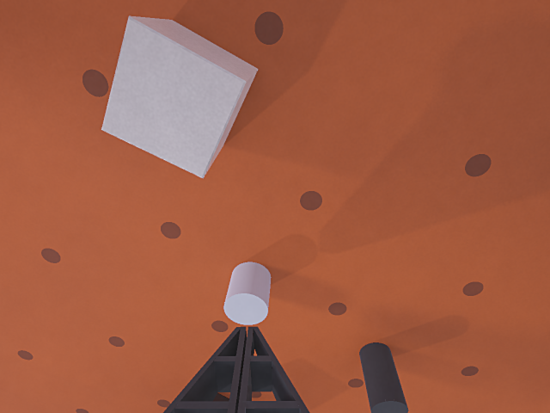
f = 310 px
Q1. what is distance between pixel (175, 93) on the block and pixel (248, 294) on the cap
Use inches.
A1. about 2.9 in

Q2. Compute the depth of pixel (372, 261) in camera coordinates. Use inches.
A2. about 4.9 in

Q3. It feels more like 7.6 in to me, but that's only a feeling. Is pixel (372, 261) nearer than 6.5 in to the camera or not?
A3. yes

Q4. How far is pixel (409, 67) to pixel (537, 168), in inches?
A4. about 2.2 in

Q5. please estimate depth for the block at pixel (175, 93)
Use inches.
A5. about 2.8 in

